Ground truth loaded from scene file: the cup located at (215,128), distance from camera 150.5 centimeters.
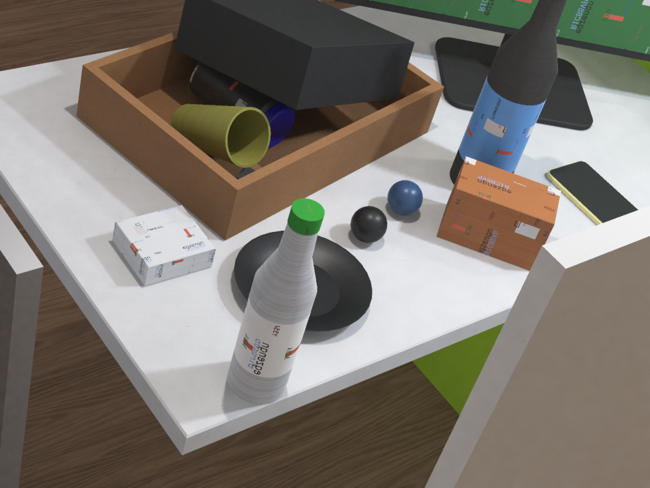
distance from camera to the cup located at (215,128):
150.5 centimeters
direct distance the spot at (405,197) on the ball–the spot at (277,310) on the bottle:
41.3 centimeters
